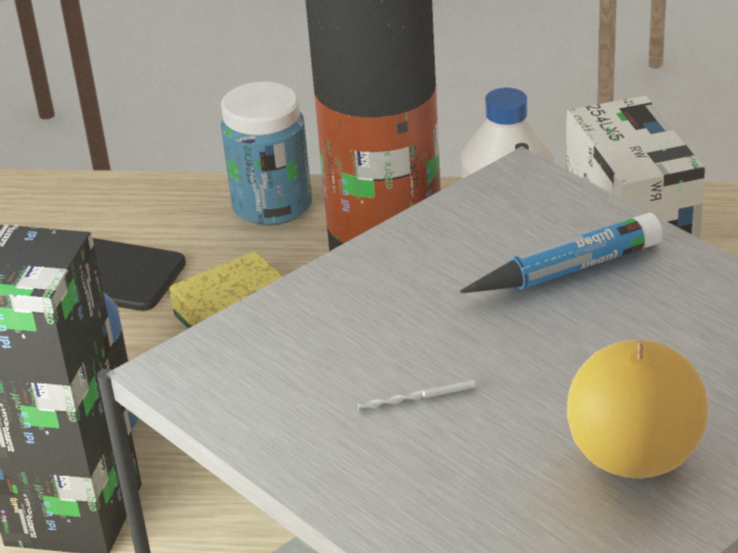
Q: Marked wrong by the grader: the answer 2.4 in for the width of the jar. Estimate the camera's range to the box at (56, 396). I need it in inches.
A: ~39.6 in
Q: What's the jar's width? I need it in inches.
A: ~2.5 in
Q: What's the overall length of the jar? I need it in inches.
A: ~4.4 in
